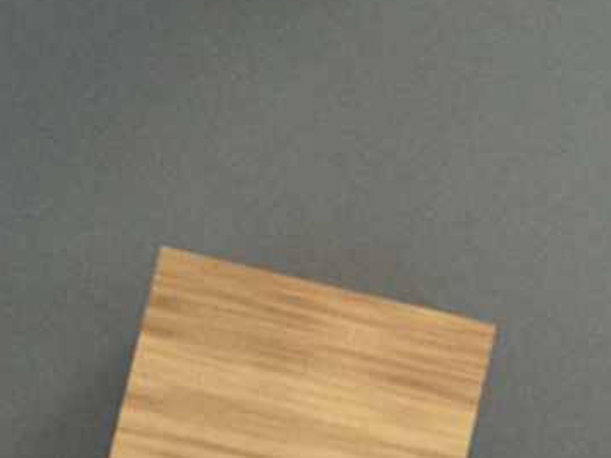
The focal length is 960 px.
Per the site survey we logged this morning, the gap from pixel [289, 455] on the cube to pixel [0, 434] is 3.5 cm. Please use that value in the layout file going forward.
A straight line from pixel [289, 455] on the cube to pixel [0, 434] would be 3.5 cm long.
